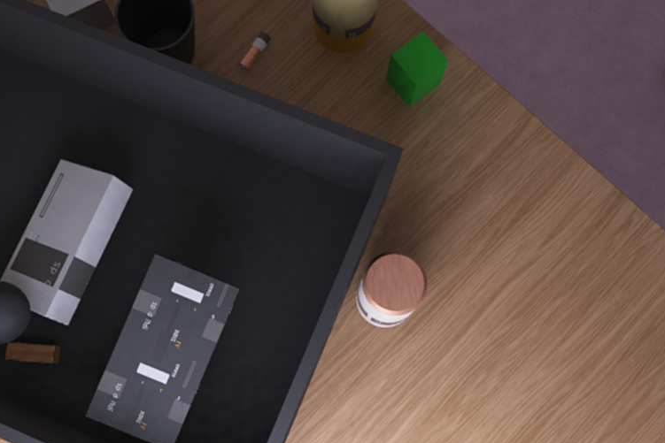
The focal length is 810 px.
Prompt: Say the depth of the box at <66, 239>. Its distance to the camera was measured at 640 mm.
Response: 640 mm

